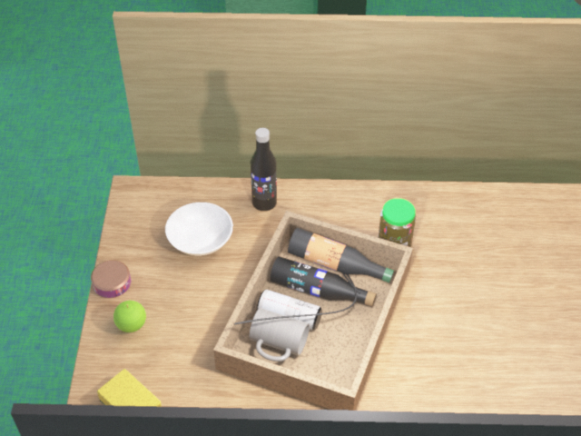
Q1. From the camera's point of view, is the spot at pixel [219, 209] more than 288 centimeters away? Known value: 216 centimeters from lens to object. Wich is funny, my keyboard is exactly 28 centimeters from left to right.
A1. No.

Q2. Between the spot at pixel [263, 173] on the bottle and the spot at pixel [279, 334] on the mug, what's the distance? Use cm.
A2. Approximately 40 centimeters.

